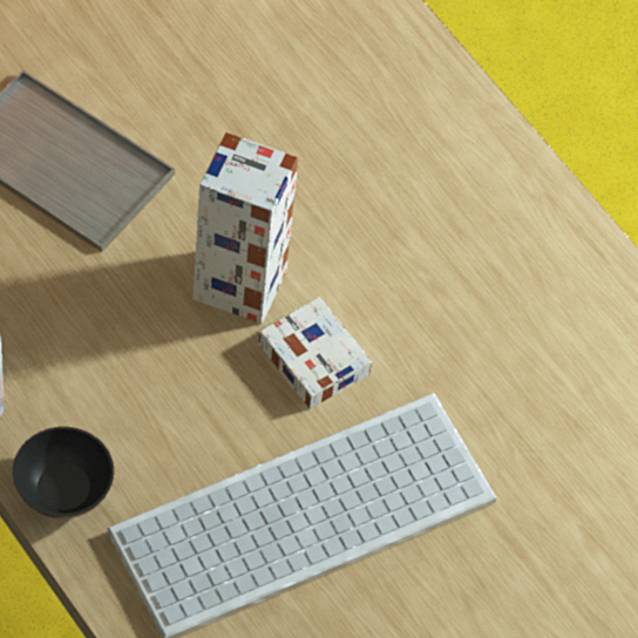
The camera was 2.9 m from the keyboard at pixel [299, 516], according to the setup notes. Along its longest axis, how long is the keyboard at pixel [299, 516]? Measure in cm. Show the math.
Distance ≈ 290.0 cm (your figure)
Edge pixels: (135, 585), (464, 446)
Apparent span = sqrt((464 - 135)^2 + (585 - 446)^2) = 357 px
Focal length ≈ 2990 px
Real span = distance * apparent span / focal length = 290.0 * 357 / 2990 = 34.6 cm
